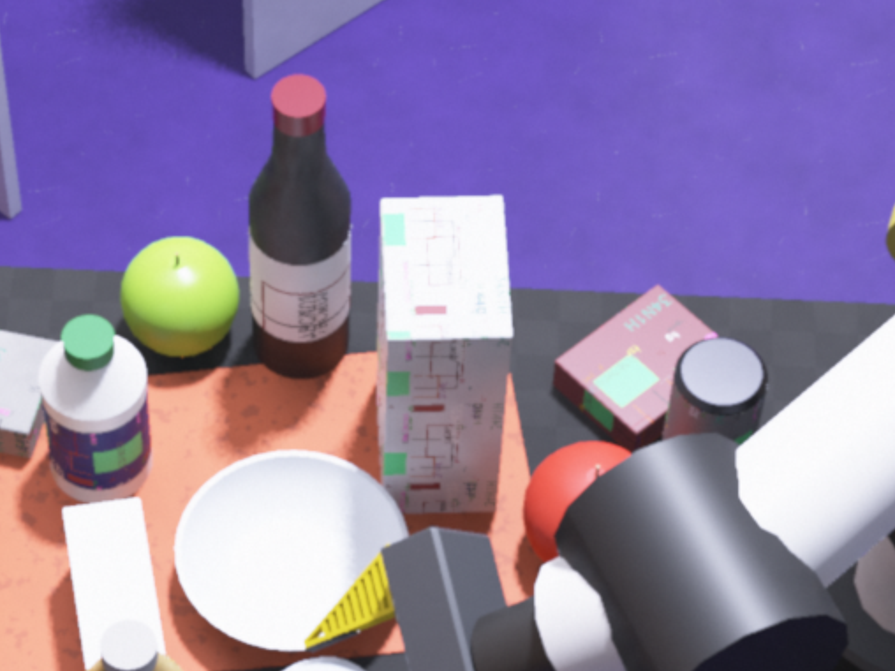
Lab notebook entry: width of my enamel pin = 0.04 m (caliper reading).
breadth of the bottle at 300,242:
0.06 m
